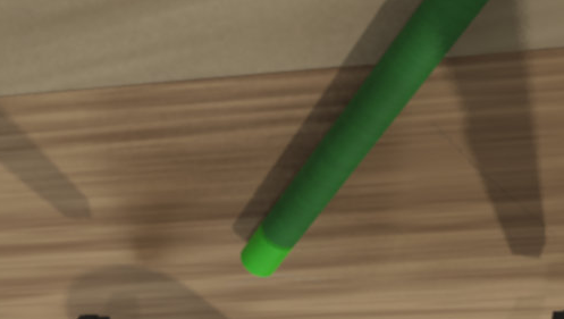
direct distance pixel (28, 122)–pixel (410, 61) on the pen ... 78mm
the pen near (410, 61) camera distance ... 93mm
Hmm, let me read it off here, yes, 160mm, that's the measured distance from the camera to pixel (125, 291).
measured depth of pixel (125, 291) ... 160mm
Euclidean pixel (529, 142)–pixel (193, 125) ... 72mm
